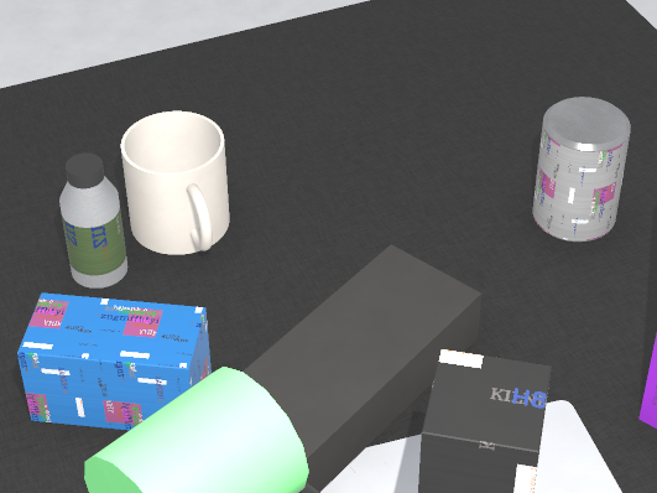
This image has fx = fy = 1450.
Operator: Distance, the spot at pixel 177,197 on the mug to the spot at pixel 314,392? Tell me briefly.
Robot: Estimated: 9.4 inches.
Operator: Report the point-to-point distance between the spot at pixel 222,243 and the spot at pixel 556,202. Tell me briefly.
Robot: ~11.6 inches
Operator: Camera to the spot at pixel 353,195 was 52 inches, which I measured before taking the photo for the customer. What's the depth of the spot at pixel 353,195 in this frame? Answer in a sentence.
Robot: I'll go with the given 52 inches.
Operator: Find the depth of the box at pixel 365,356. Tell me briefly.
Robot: 43.3 inches.
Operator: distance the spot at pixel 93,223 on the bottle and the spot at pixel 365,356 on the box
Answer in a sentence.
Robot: I get 10.1 inches.
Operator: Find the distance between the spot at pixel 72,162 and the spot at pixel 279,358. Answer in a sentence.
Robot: It comes to 9.5 inches.
